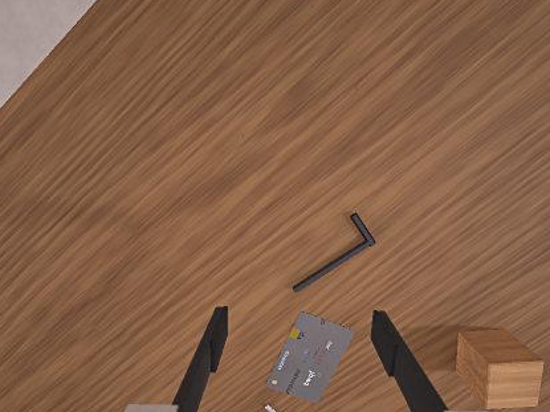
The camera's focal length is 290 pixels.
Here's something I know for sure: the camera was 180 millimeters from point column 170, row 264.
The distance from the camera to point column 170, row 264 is 180 millimeters.
